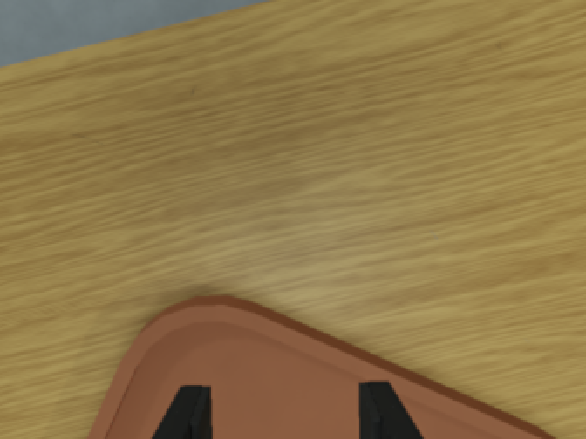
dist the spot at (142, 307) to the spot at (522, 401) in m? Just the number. 0.171
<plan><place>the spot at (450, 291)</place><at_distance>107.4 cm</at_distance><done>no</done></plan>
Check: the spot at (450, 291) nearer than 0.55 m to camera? Yes.
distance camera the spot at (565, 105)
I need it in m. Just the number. 0.222
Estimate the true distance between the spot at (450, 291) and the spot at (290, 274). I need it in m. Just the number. 0.069
